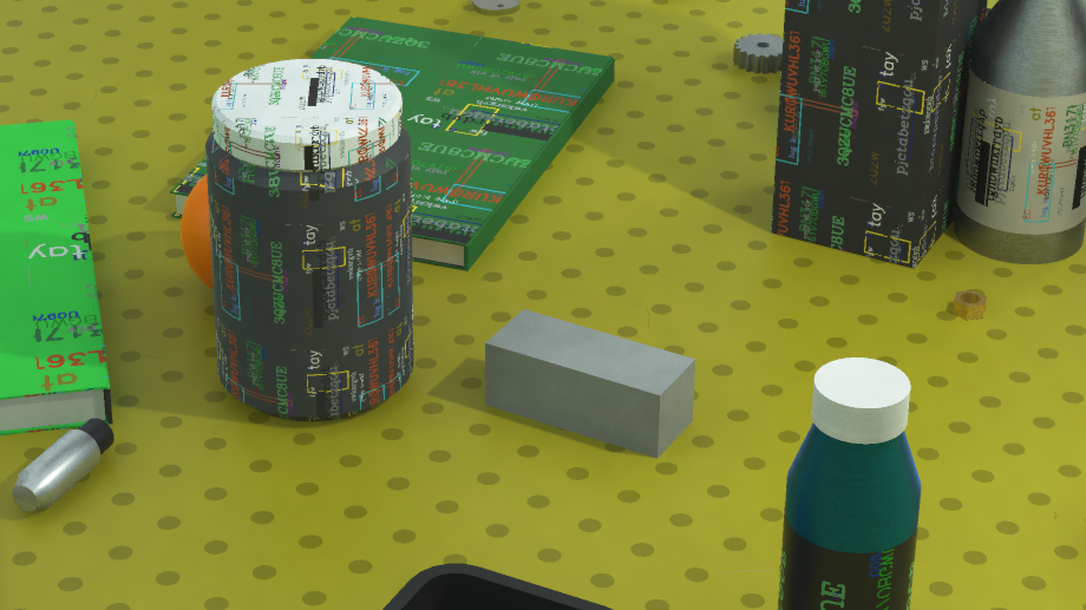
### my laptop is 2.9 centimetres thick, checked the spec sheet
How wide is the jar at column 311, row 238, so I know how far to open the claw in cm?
7.6

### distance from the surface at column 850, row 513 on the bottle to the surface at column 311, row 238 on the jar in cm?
25.5

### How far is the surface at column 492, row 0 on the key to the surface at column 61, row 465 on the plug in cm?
48.5

